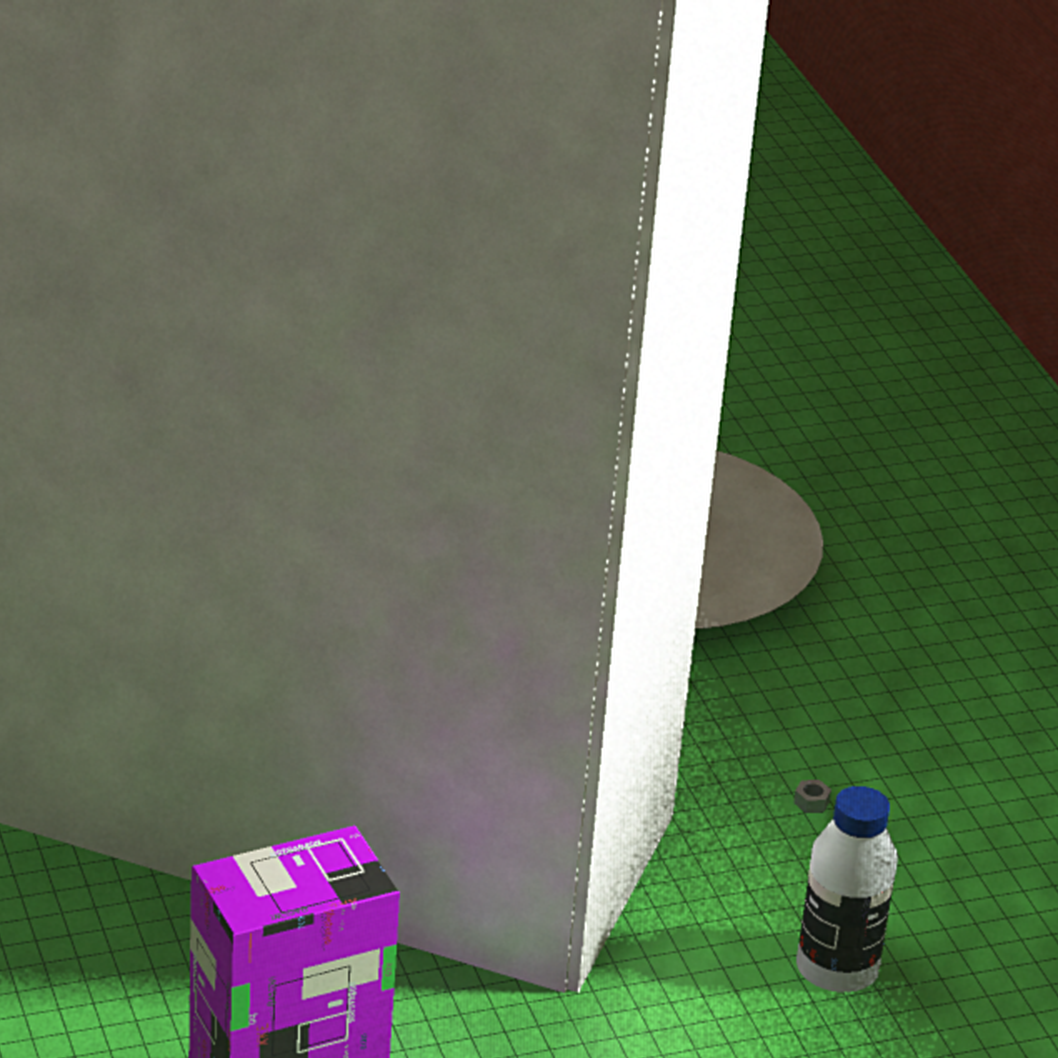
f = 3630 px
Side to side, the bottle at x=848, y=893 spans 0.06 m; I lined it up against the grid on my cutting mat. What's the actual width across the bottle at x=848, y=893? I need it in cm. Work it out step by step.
Physical size ≈ 6.0 cm (from the question)
There's nothing to calculate: the width is 6.0 cm.
